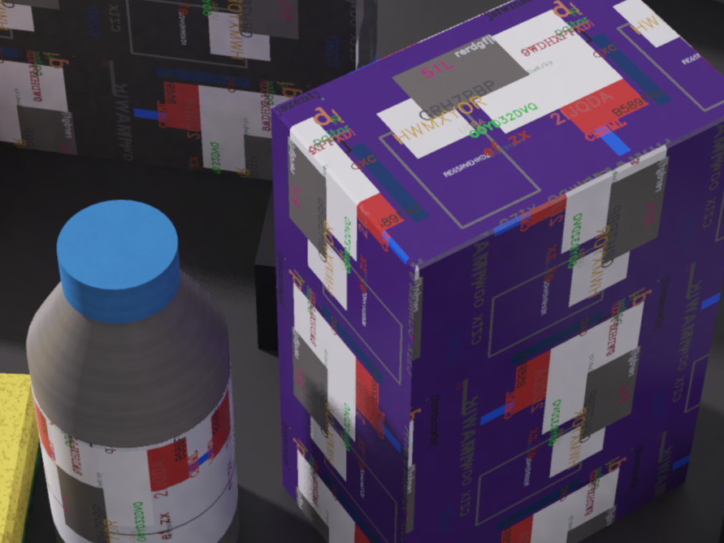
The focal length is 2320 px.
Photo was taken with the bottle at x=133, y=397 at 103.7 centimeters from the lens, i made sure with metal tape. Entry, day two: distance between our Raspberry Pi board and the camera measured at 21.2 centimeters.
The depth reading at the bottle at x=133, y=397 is 103.7 centimeters.
